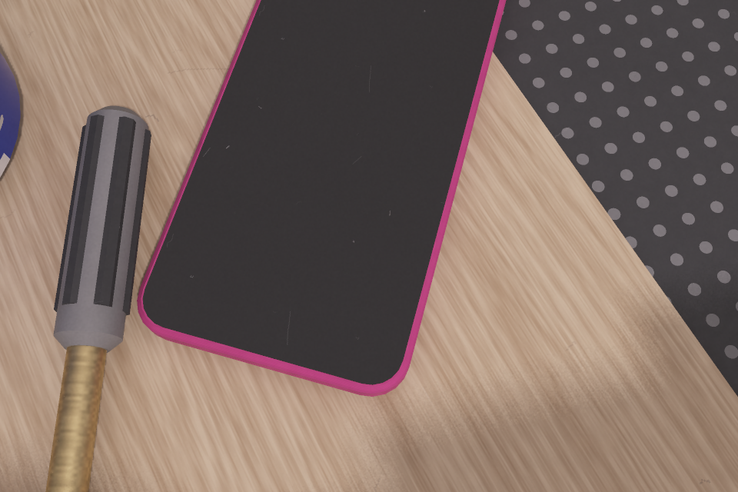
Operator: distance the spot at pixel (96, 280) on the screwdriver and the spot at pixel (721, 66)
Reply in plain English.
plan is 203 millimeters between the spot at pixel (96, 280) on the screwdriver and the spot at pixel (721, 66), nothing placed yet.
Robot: I get 198 millimeters.
